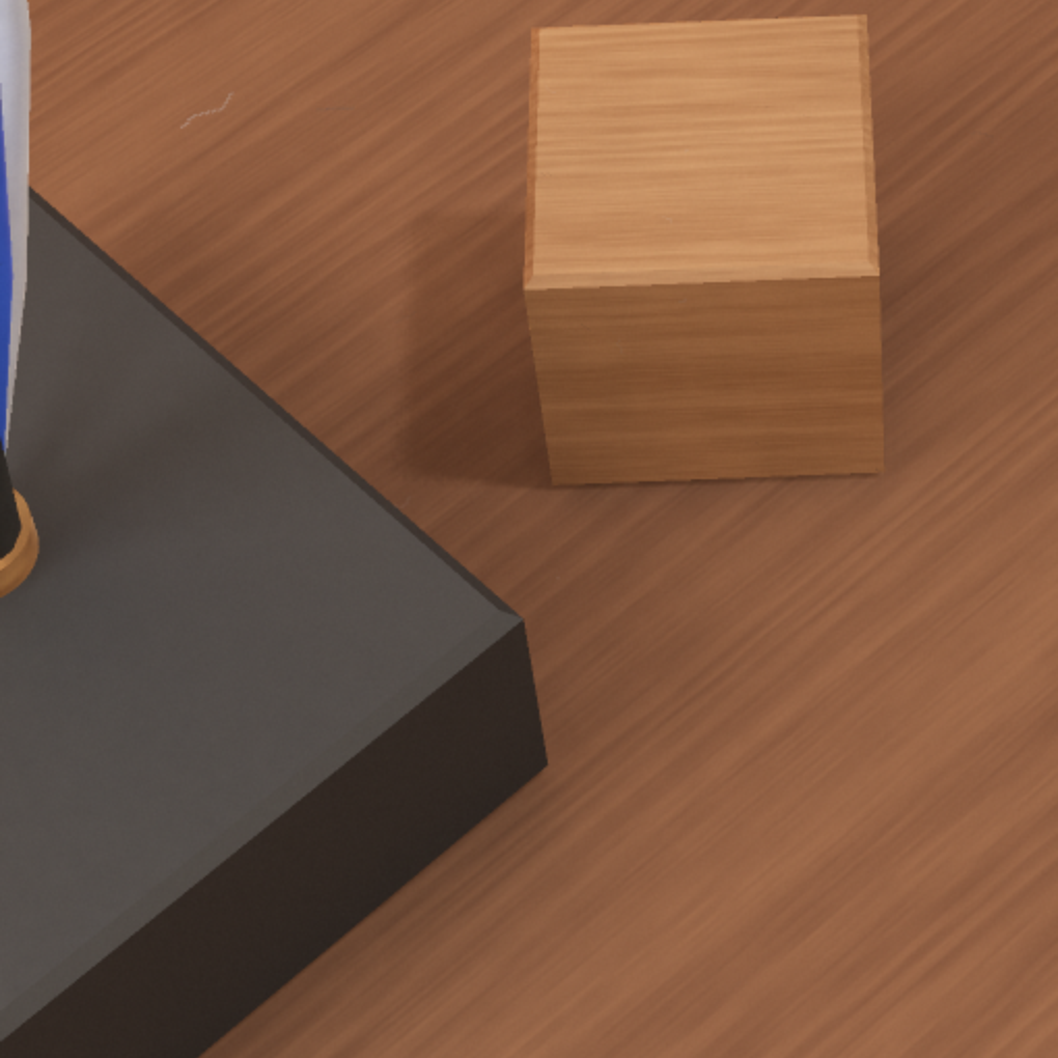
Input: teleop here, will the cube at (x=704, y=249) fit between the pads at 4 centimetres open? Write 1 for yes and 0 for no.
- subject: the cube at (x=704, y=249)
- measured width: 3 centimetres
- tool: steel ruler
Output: 1.
